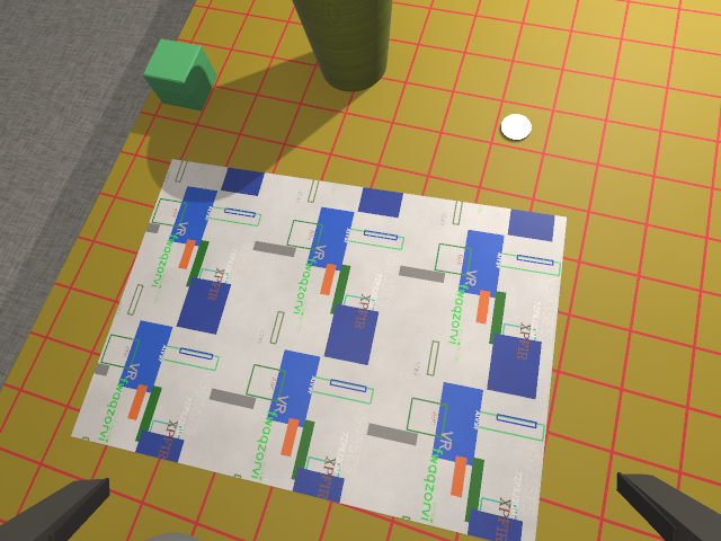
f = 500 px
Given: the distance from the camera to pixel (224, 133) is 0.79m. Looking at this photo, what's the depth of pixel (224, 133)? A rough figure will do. 0.79m
